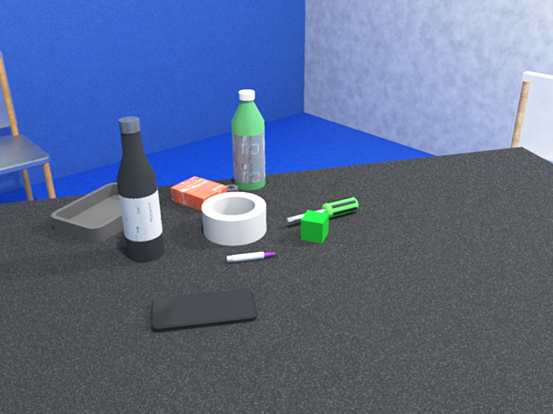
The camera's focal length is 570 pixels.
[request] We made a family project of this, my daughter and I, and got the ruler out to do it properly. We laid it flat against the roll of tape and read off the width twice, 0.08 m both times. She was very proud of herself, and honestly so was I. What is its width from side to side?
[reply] 0.08 m
